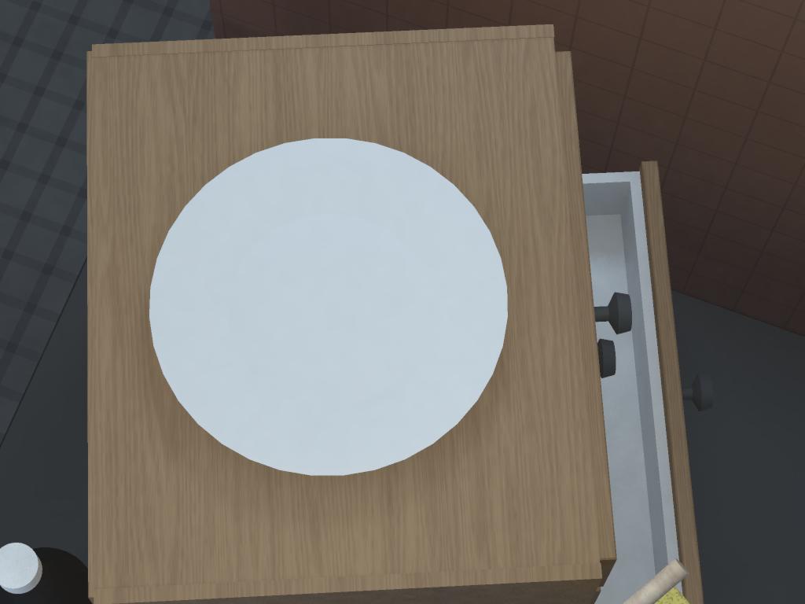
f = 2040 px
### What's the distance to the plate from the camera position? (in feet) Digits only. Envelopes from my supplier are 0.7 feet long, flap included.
4.2

